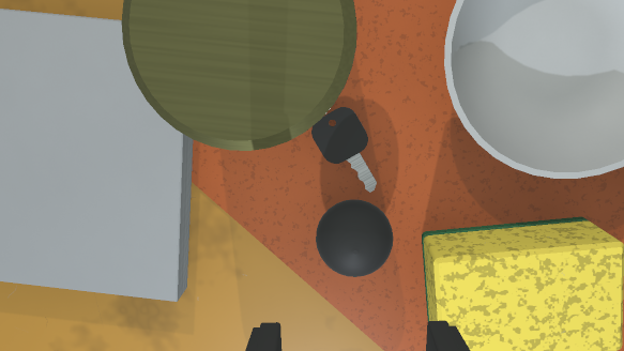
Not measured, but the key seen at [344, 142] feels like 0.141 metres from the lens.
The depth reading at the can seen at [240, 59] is 0.156 metres.
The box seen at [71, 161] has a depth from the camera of 0.261 metres.
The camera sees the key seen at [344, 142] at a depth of 0.268 metres.
